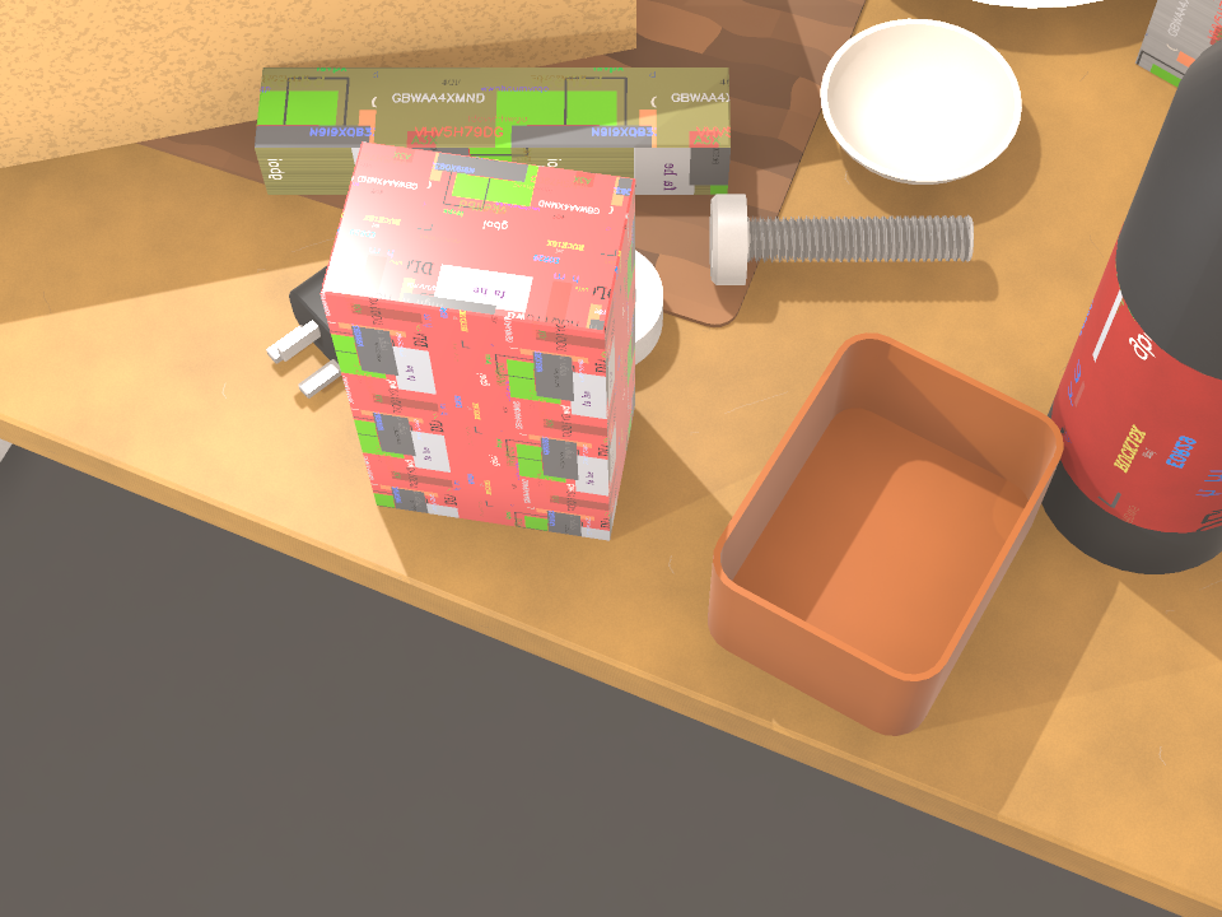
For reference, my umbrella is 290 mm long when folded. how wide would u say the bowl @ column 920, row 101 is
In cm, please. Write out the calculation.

Depth ≈ 86.7 cm
Endpoints: (821, 101), (1020, 101)
Apparent span = 1020 − 821 = 199 px
Focal length ≈ 1990 px
Physical span = depth × apparent span / focal length = 86.7 × 199 / 1990 = 8.7 cm
